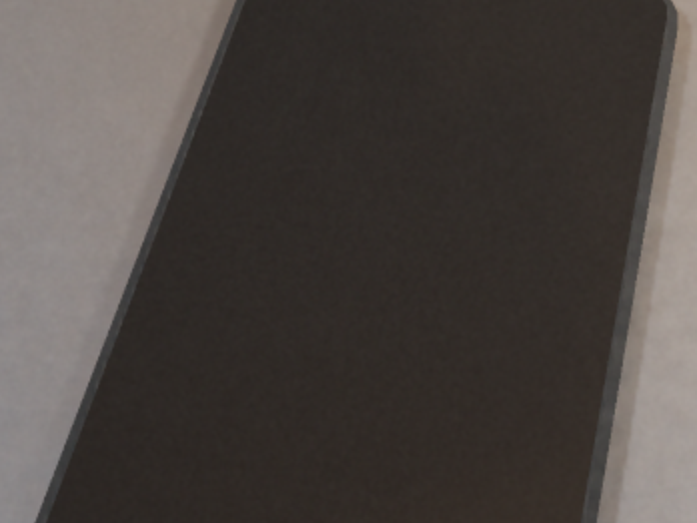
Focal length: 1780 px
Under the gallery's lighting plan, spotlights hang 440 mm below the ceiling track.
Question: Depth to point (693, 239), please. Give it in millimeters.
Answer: ~270 millimeters

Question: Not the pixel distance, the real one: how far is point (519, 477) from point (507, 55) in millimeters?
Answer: ~77 millimeters

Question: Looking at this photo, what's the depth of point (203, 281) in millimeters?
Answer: ~255 millimeters

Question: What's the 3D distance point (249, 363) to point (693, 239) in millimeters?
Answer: ~72 millimeters

